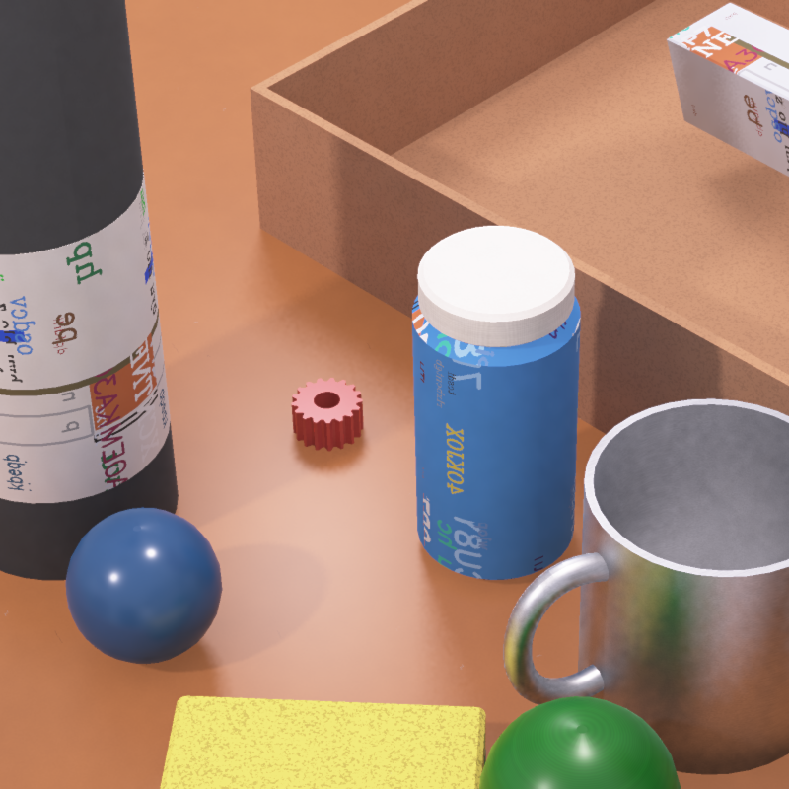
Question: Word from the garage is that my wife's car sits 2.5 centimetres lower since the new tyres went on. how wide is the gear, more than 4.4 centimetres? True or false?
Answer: false

